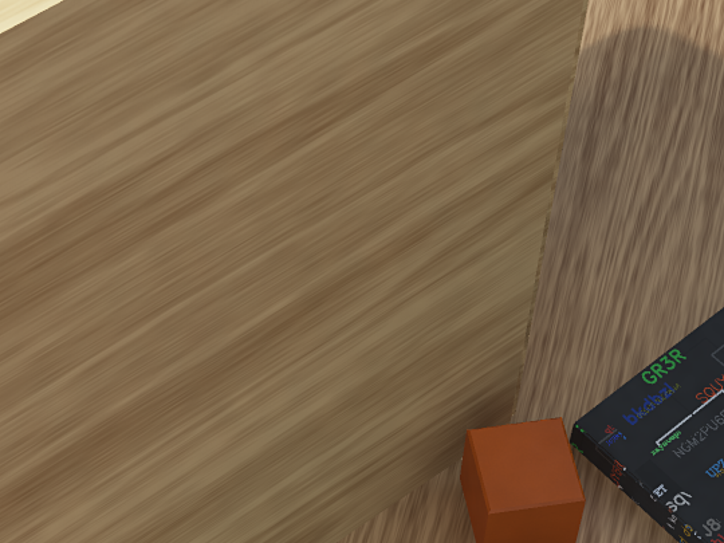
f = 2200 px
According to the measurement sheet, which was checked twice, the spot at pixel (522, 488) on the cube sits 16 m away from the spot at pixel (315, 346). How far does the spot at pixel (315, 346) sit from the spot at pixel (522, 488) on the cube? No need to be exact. That 16 m doesn't fit this picture. I'd estimate 16 cm.
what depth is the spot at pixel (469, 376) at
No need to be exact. 99 cm
